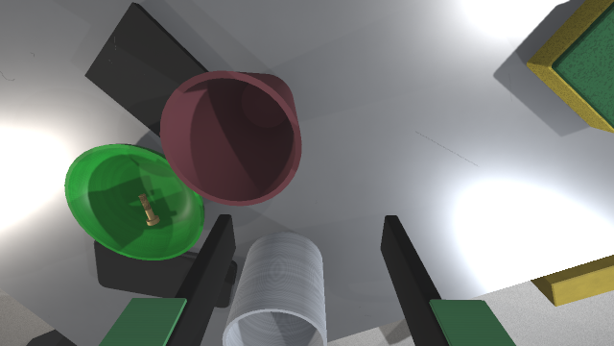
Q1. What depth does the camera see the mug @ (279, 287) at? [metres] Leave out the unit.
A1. 0.22

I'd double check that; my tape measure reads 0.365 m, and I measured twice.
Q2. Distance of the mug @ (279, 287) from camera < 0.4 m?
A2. Yes

